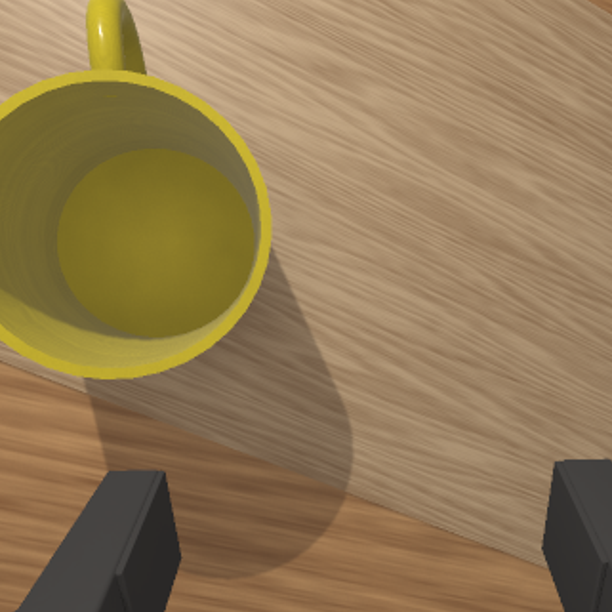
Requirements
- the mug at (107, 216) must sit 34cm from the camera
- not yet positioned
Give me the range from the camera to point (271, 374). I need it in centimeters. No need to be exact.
Approximately 26cm.
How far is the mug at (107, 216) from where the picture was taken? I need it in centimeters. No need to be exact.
Approximately 25cm.
